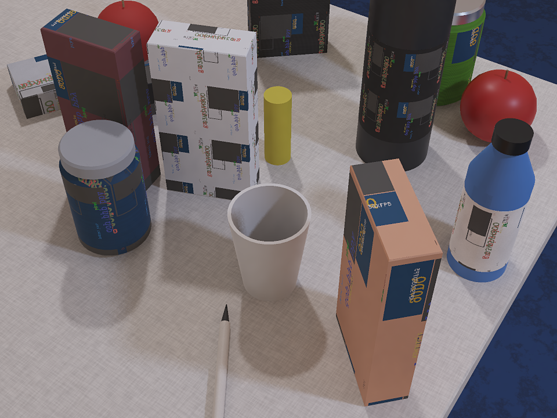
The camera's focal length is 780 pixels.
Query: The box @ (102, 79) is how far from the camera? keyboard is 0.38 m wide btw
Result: The depth of the box @ (102, 79) is 0.677 m.
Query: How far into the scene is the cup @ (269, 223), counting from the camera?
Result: In camera coordinates, the cup @ (269, 223) has a depth of 0.685 m.
